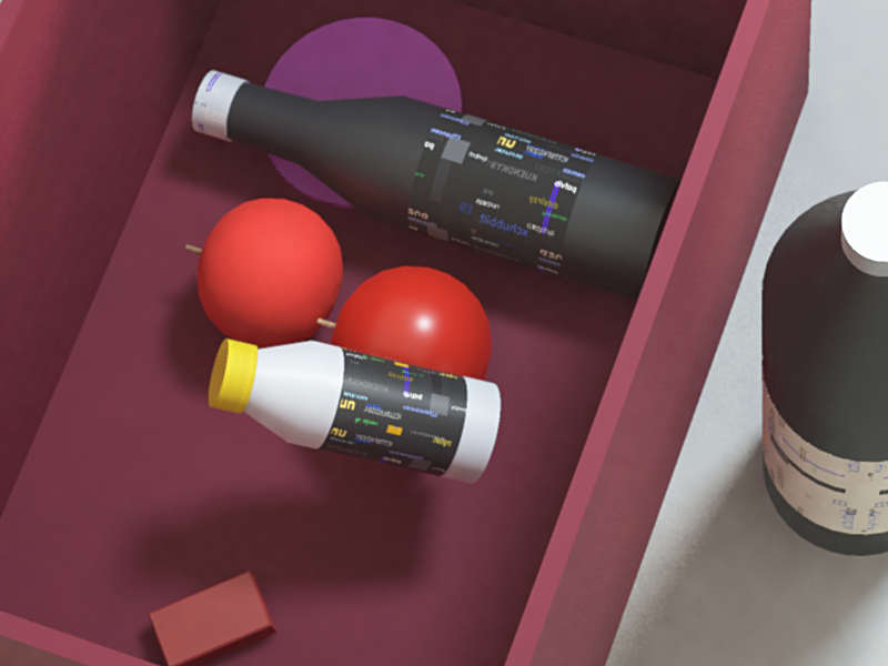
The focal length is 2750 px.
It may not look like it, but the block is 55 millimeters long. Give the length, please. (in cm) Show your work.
Physical size = 5.5 cm (as stated)
So the length is 5.5 cm.
